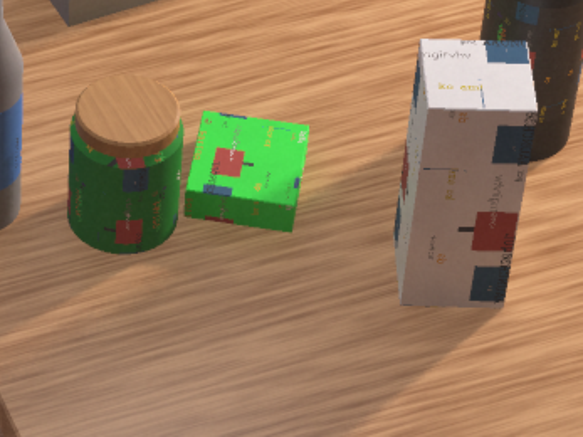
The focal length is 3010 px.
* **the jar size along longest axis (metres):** 0.13
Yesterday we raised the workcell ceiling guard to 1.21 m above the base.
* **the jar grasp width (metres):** 0.08
